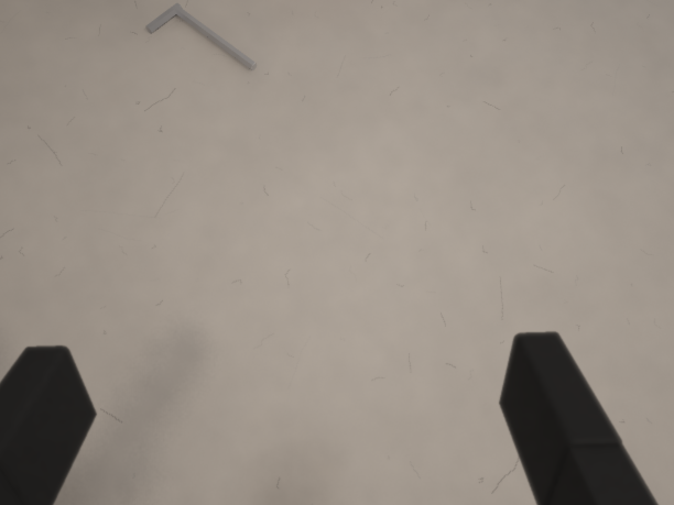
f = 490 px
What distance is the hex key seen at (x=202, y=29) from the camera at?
roughly 349 mm
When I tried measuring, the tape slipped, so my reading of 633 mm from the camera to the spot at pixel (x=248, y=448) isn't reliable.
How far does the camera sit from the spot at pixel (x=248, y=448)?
roughly 260 mm
